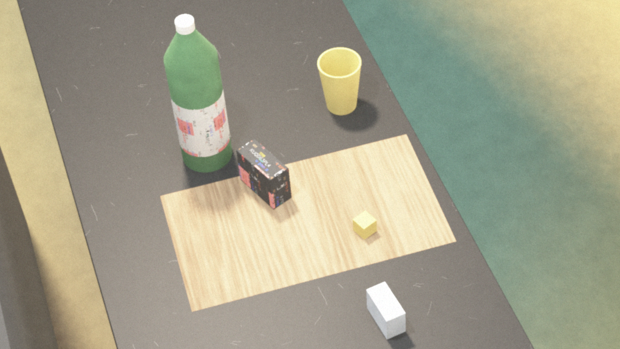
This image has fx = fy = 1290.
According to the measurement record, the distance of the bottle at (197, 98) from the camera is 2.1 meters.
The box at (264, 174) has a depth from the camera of 2.1 meters.
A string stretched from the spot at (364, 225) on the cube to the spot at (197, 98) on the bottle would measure 0.3 meters.
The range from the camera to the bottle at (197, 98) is 2.1 meters.
